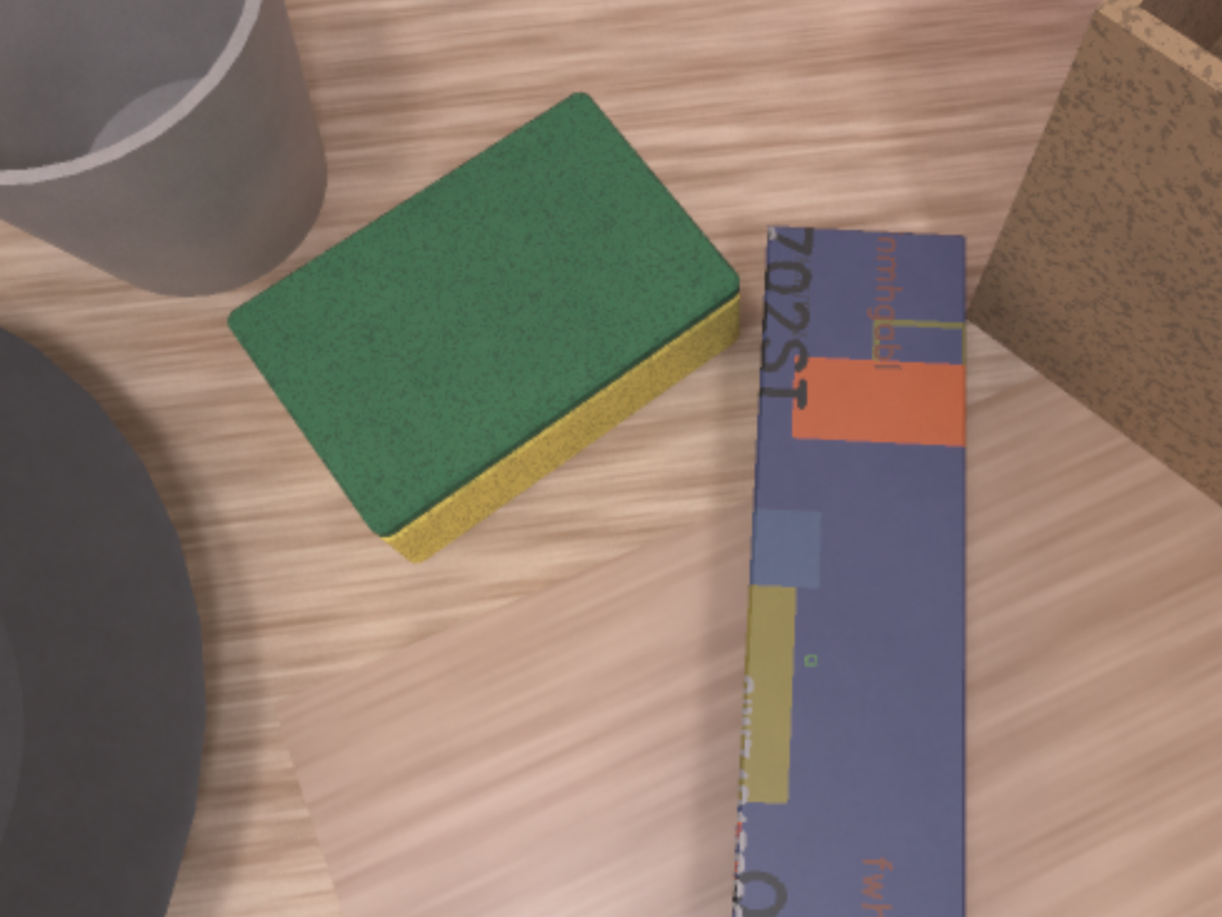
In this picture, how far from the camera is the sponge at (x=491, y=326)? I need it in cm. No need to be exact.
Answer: 27 cm
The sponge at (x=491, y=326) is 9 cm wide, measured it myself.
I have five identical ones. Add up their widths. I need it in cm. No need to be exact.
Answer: 45 cm
